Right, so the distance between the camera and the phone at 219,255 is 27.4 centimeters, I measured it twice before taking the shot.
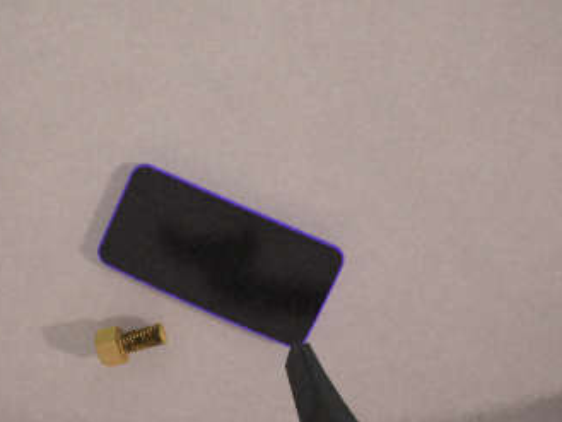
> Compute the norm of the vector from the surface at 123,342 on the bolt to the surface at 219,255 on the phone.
about 7.3 centimeters
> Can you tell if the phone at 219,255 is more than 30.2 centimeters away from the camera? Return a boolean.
false
